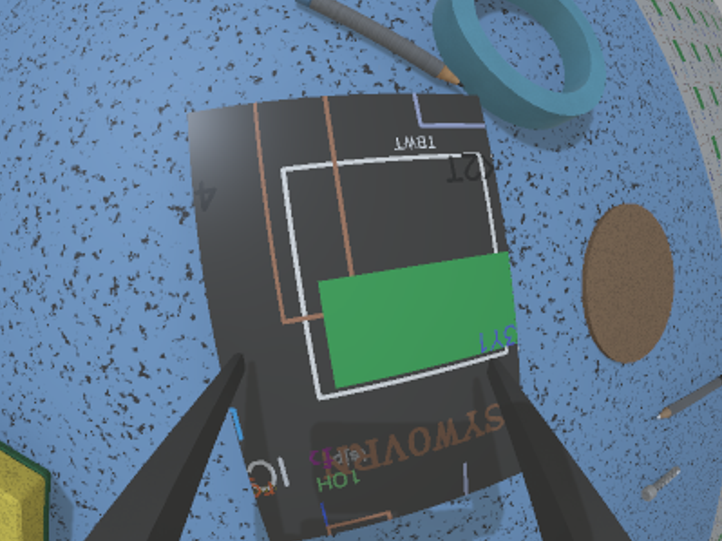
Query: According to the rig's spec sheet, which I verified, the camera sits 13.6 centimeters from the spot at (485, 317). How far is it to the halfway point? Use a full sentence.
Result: That would be 6.8 centimeters.
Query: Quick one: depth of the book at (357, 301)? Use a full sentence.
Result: The distance between the lens and the book at (357, 301) is 12.5 centimeters.
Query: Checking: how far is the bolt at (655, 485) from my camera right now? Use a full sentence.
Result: The camera is separated from the bolt at (655, 485) by 17.4 centimeters.
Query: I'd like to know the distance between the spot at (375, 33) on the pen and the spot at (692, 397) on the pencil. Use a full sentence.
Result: A straight line from the spot at (375, 33) on the pen to the spot at (692, 397) on the pencil would be 28.3 centimeters long.
